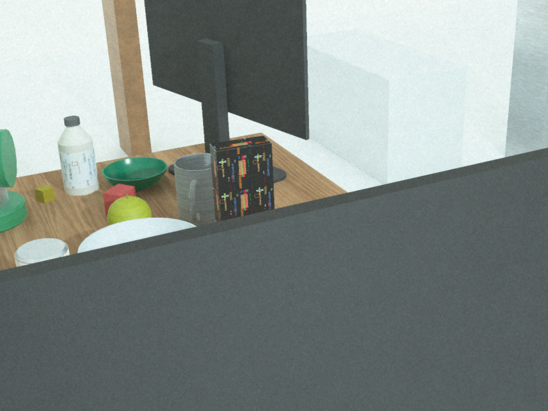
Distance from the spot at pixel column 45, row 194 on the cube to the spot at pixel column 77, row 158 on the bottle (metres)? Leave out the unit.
0.09
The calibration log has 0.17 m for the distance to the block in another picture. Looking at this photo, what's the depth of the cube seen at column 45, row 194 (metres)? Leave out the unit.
1.55
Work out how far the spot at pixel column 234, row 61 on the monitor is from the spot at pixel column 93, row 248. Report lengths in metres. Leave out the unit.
0.47
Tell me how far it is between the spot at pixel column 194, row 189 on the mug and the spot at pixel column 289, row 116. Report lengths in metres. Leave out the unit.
0.22
